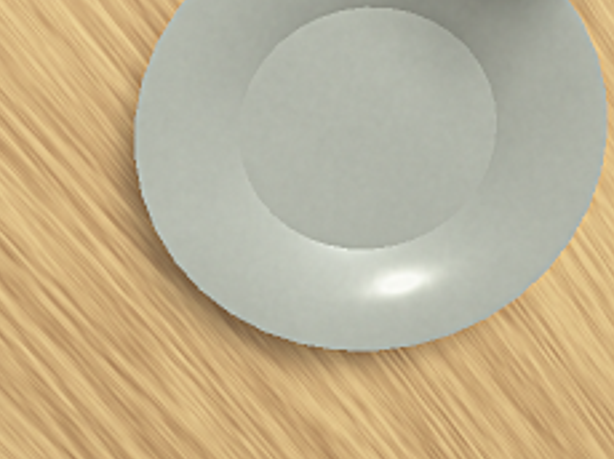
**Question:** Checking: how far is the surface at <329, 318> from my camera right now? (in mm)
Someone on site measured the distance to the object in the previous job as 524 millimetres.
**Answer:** 412 millimetres

